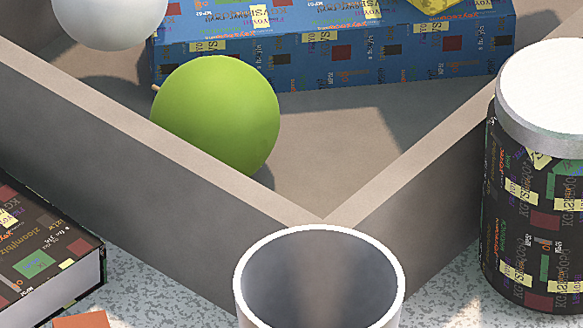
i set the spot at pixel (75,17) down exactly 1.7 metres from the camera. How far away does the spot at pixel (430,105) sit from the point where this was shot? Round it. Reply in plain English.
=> The camera is 1.8 metres from the spot at pixel (430,105).
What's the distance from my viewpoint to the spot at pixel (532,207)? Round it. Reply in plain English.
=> Depth: 1.6 metres.
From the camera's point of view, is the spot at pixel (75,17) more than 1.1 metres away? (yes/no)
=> Yes
